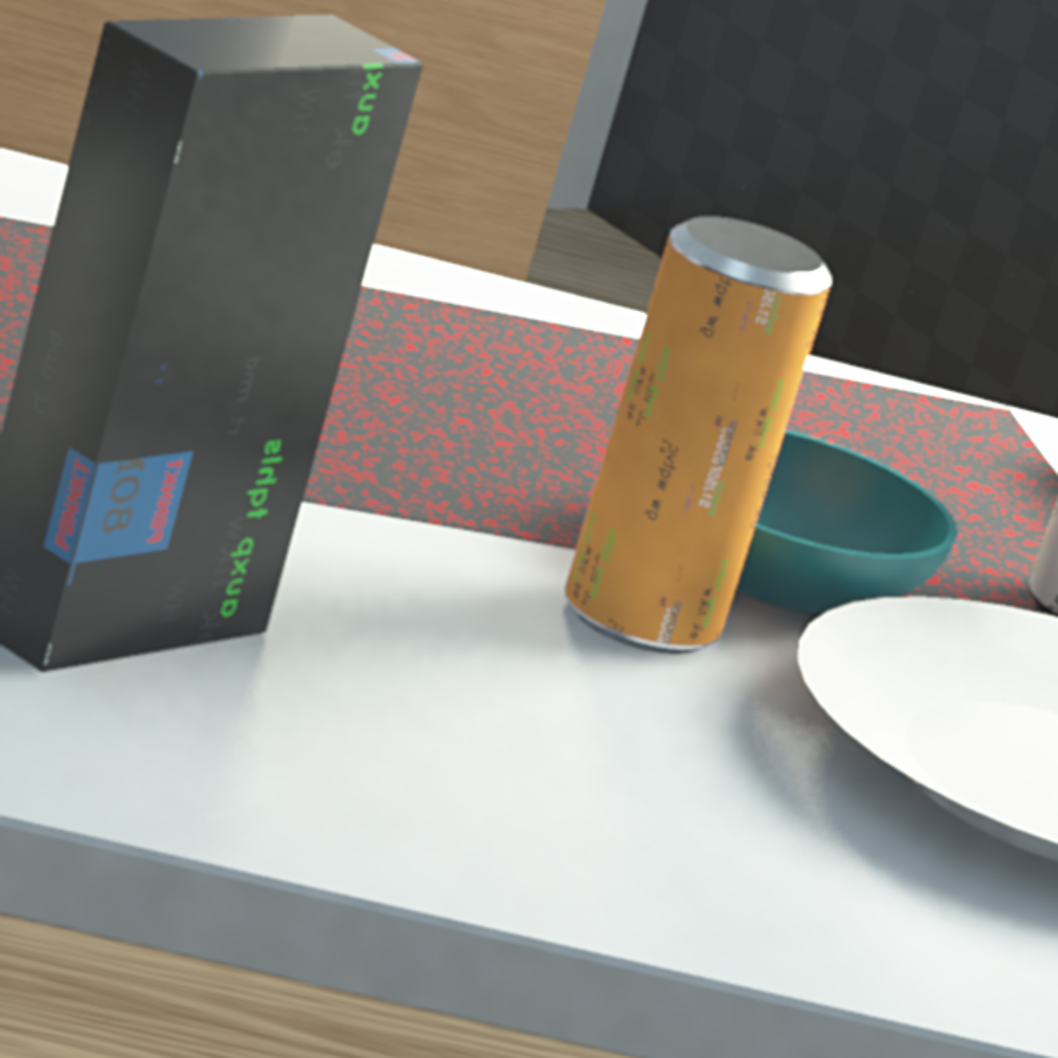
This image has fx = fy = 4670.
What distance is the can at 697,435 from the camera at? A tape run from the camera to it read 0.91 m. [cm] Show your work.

Distance ~ 91.0 cm (your figure)
There's nothing to calculate: the depth is 91.0 cm.
